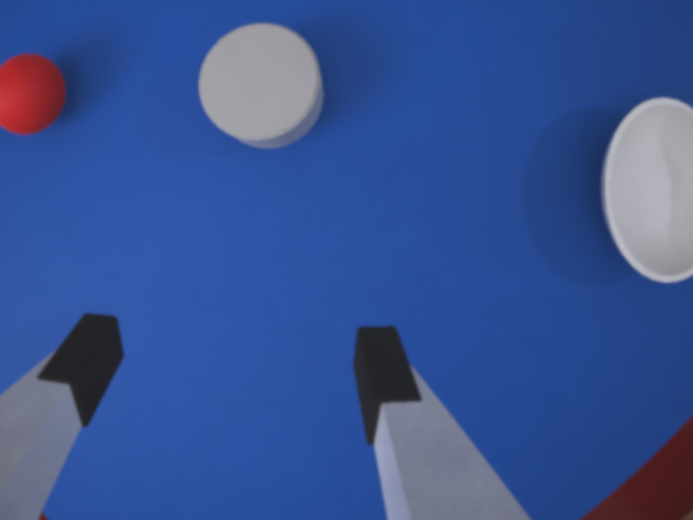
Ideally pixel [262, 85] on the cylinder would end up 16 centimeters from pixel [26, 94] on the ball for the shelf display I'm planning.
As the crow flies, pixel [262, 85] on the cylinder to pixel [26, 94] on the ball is 10.8 centimeters.
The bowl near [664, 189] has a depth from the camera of 19.1 centimeters.
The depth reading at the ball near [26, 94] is 15.3 centimeters.
